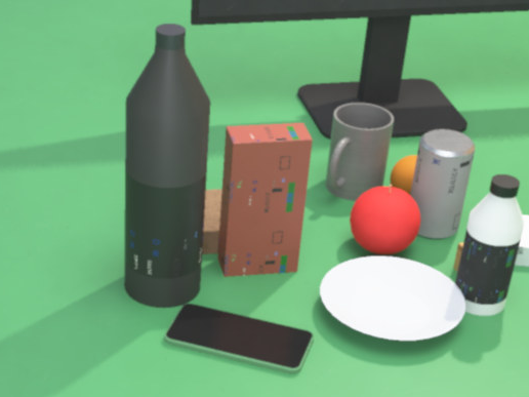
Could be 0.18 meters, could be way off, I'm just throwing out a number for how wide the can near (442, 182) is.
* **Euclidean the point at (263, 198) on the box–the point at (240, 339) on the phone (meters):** 0.17
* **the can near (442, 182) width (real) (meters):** 0.06
